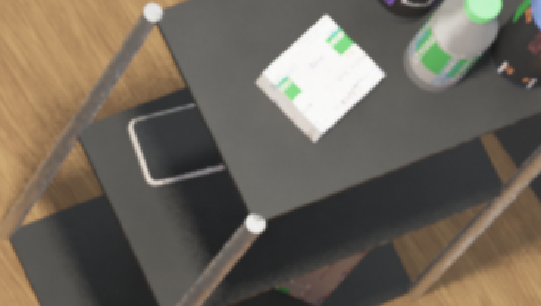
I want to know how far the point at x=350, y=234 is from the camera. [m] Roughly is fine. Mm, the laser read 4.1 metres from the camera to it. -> 4.1 metres.
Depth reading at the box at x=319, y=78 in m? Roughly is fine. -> ~3.8 metres.
